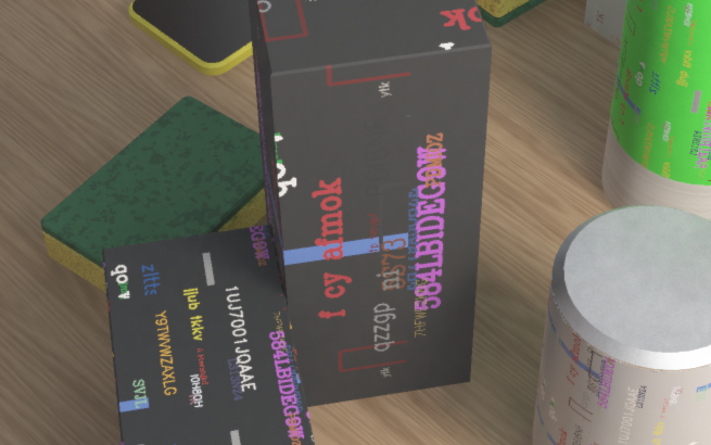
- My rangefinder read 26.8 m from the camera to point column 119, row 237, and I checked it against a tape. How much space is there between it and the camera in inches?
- I think there's been a mix-up: it looks like 26.8 inches, not 26.8 m.
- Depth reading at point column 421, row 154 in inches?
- Around 21.6 inches.
